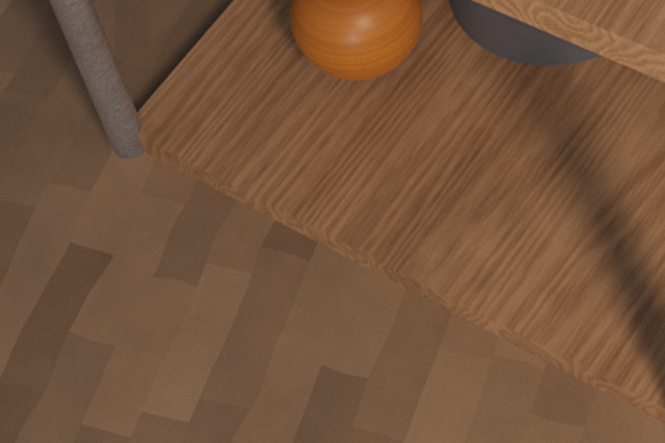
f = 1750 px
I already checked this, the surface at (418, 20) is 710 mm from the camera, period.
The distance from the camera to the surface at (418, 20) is 710 mm.
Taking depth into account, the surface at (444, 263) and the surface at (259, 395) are 88 mm apart.
